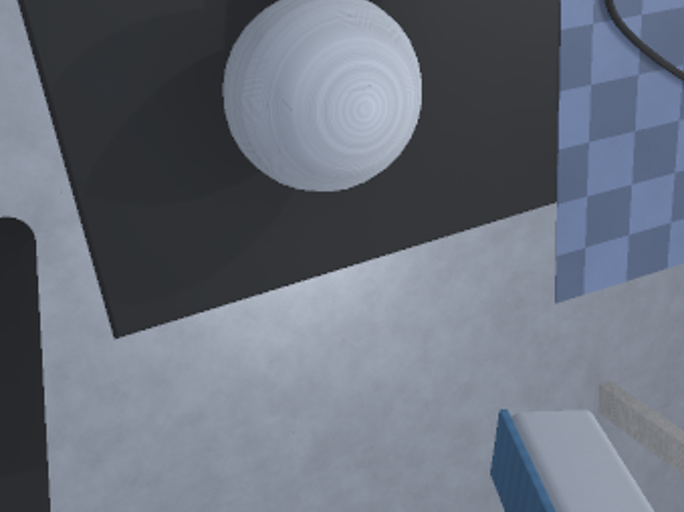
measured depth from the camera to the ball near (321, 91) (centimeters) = 20.2
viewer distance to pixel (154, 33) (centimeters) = 23.6
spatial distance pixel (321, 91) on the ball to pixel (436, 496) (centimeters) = 163.4
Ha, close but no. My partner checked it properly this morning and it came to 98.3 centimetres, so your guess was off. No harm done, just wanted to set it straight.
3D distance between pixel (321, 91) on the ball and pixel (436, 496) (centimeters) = 98.3
